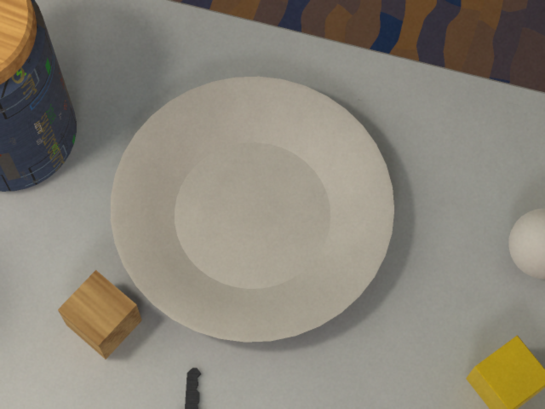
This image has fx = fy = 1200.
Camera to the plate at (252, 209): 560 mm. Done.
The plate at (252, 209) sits 560 mm from the camera.
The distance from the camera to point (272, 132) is 571 mm.
